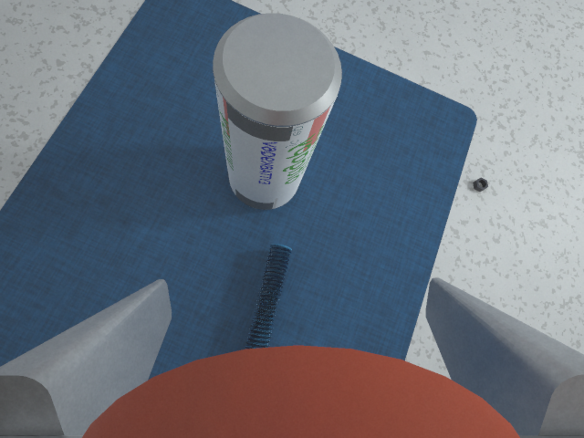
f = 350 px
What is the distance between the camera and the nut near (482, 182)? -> 11.5 inches
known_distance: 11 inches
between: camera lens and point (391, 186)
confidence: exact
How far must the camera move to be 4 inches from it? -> 7 inches
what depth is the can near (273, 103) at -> 5.3 inches
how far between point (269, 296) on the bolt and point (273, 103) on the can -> 5.3 inches
